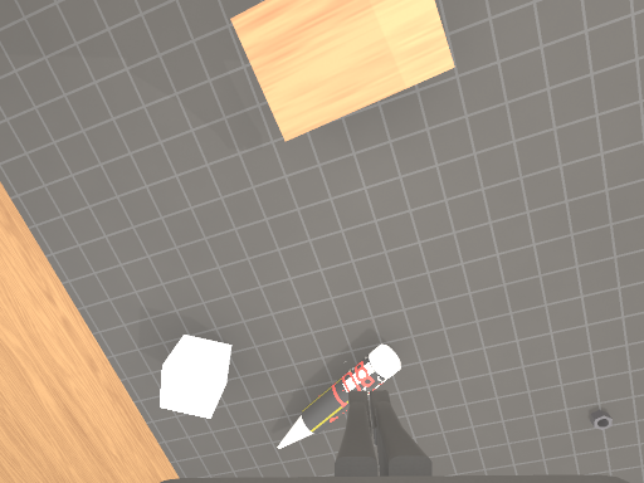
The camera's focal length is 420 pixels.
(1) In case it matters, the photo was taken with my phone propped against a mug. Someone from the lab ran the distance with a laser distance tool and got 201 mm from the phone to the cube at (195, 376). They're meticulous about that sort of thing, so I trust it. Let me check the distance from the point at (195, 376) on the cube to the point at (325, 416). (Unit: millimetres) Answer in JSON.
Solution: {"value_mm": 69}
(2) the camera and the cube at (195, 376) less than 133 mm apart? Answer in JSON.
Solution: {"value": false}
